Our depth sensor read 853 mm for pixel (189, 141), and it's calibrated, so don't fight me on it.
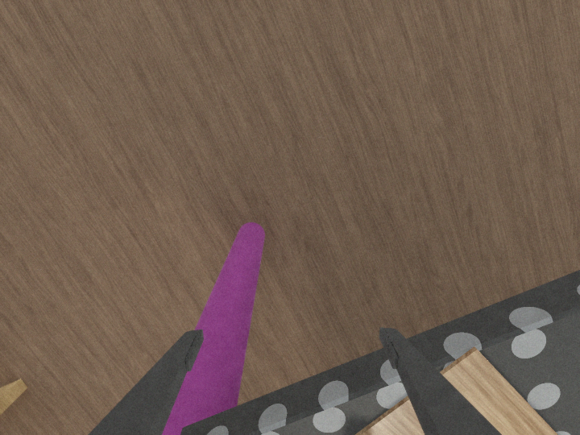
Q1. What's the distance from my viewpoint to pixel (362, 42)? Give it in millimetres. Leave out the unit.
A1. 799

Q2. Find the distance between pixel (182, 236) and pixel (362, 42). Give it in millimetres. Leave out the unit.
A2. 747

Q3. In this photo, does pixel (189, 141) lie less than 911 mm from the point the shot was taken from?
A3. yes

